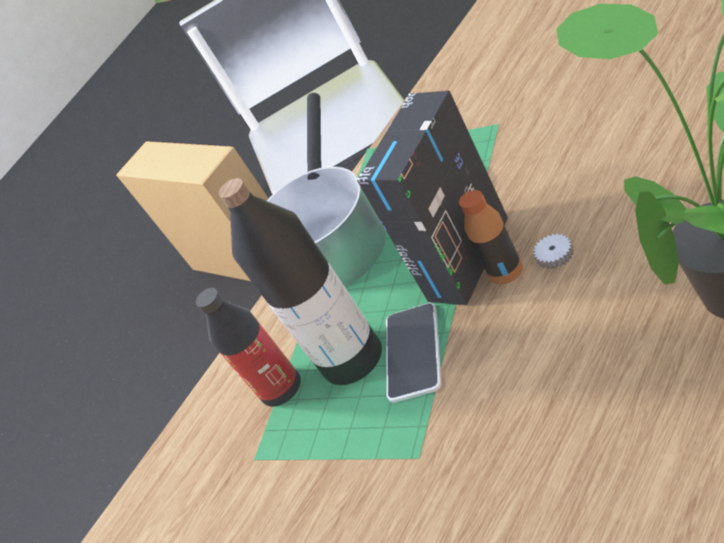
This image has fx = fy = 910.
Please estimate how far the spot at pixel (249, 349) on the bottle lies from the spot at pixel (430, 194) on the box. Straight line: 29.2 centimeters.
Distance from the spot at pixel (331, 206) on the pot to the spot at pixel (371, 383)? I'd say 35.5 centimeters.
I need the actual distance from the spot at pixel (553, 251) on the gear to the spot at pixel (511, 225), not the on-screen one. My estimate is 10.1 centimeters.
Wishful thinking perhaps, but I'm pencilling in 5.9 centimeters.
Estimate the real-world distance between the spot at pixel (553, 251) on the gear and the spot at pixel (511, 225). My estimate is 10.1 centimeters.
